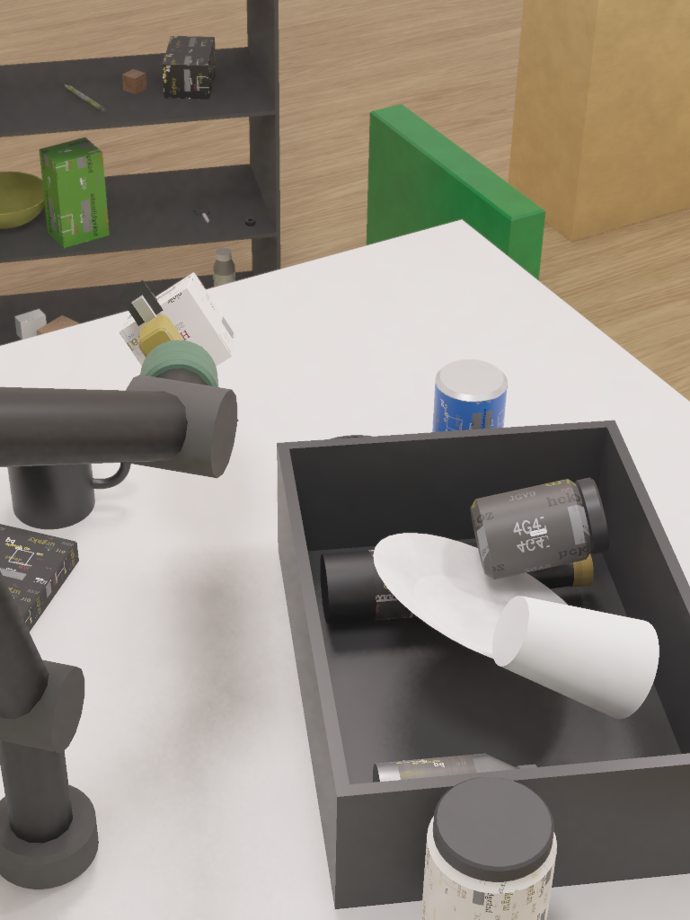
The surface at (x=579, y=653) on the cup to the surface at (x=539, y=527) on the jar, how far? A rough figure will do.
about 17 cm

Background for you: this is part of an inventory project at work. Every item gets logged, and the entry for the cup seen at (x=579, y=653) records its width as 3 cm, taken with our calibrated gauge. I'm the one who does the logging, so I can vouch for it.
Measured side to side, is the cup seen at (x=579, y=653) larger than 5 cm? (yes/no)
no

